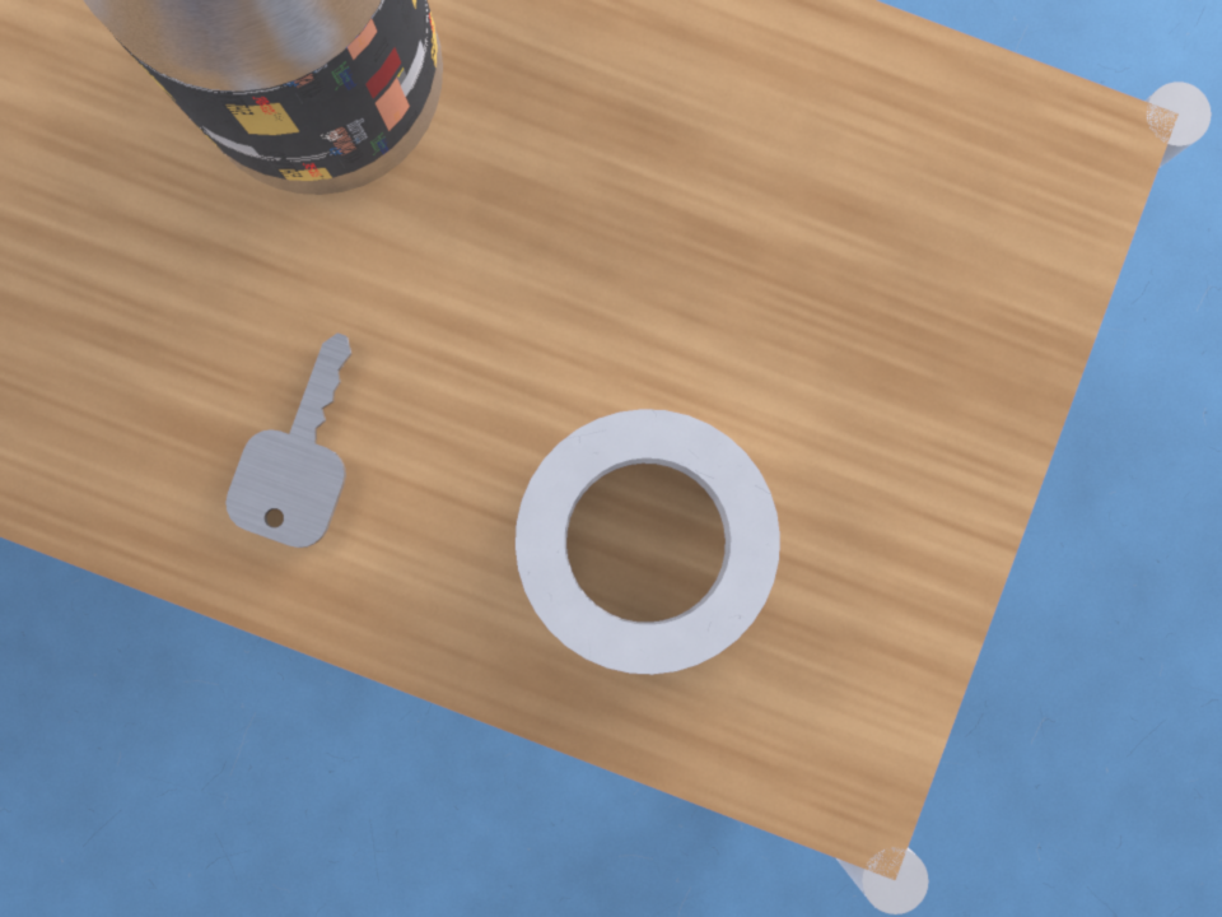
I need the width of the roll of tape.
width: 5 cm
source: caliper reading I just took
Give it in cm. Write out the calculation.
Real span: about 5.0 cm (as stated)
There's nothing to calculate: the width is 5.0 cm.
